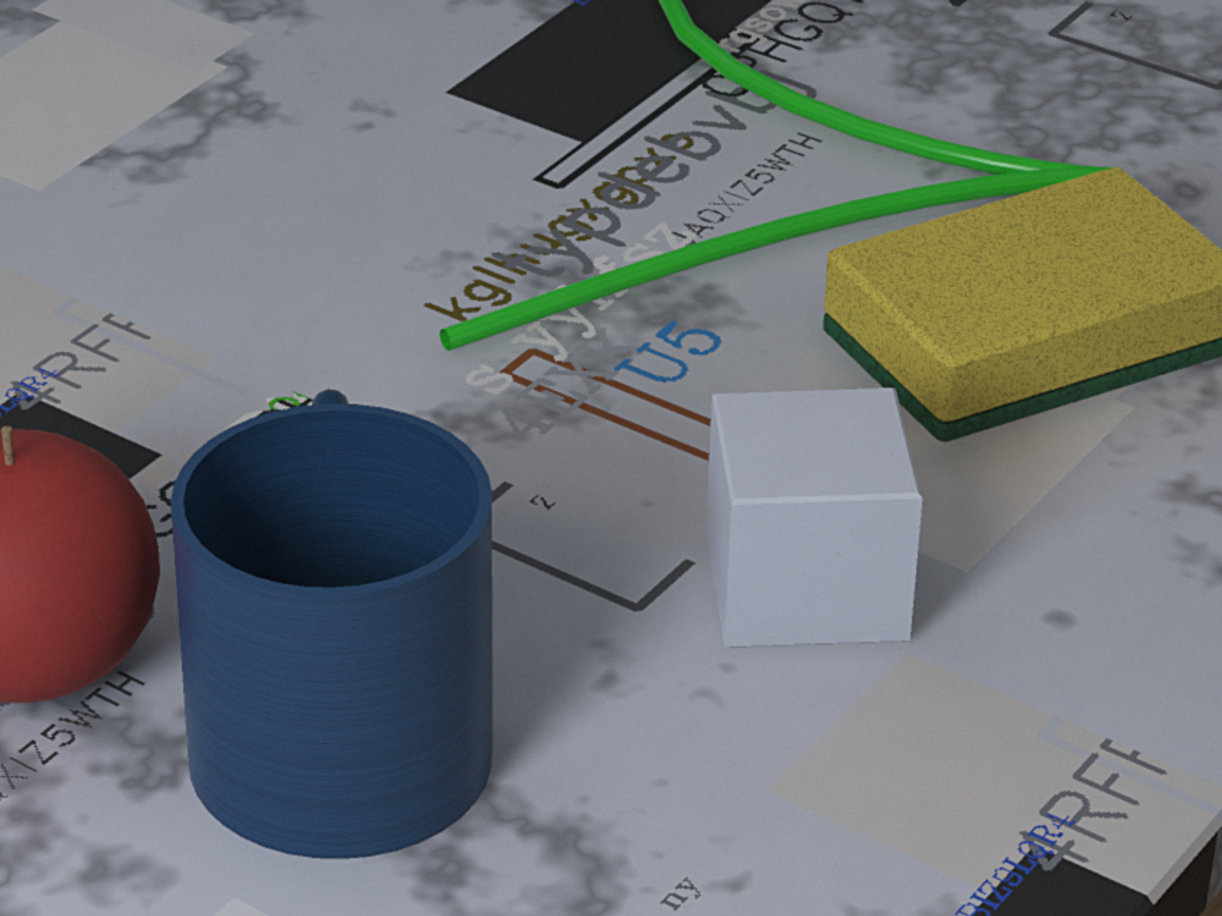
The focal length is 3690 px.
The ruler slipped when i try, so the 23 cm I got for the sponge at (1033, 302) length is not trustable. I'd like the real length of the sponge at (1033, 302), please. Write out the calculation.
Depth ≈ 104.6 cm
Edges: (852, 356), (1219, 249)
Size in pixels = sqrt((1219 - 852)^2 + (356 - 249)^2) = 382 px
Actual size = depth * size in pixels / focal length = 104.6 * 382 / 3690 = 10.8 cm
